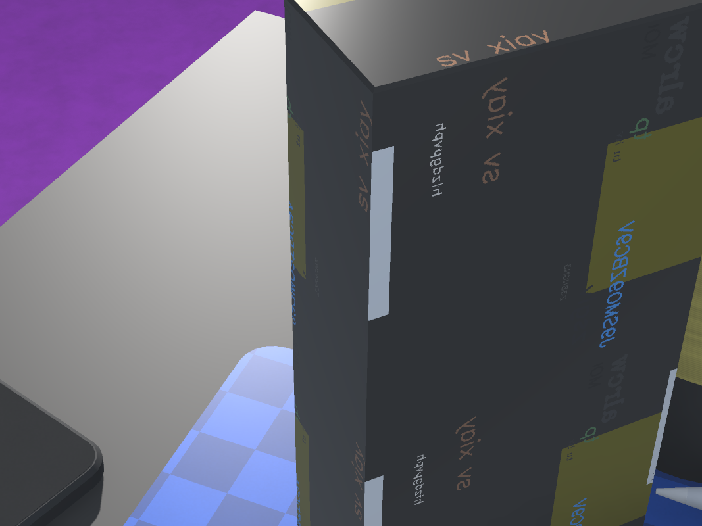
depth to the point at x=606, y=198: 30 centimeters
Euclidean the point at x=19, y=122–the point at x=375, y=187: 197 centimeters
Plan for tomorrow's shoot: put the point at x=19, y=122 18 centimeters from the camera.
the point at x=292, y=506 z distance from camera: 42 centimeters
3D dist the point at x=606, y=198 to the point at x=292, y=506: 16 centimeters
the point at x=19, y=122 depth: 216 centimeters
